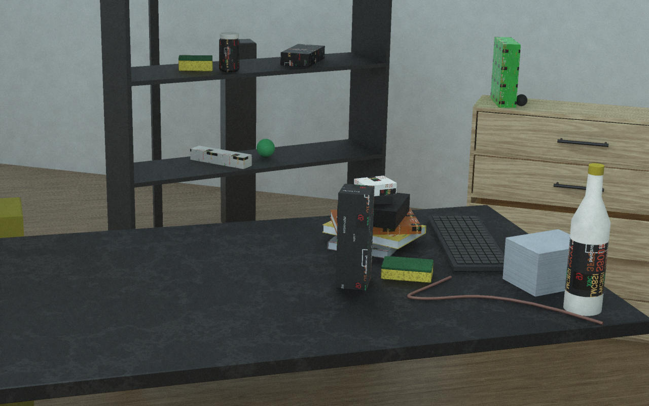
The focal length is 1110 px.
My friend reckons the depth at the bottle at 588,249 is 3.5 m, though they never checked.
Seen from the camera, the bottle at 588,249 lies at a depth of 2.17 m.
